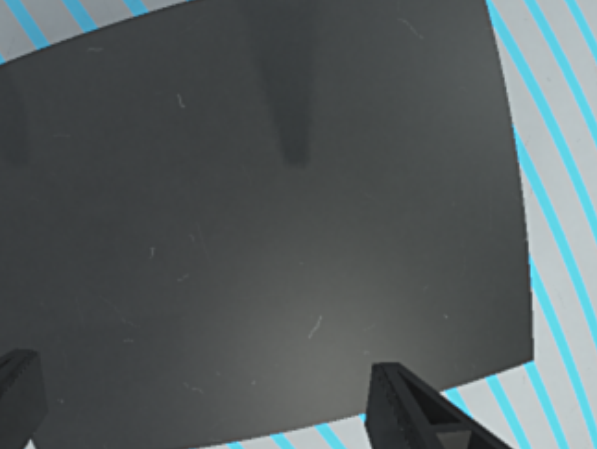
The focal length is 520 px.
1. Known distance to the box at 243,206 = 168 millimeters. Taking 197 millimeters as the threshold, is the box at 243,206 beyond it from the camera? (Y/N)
N
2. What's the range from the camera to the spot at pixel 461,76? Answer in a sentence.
The depth is 164 millimeters.
